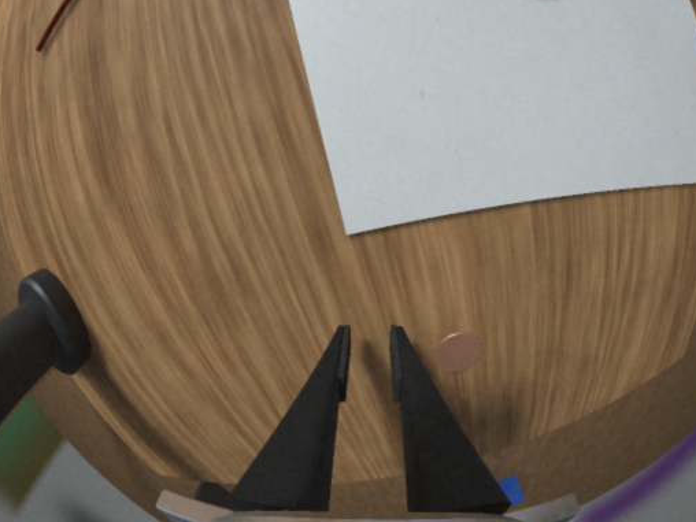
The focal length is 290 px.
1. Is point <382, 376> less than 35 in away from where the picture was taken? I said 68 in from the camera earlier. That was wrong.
yes
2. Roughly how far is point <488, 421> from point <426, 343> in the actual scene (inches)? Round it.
3 in
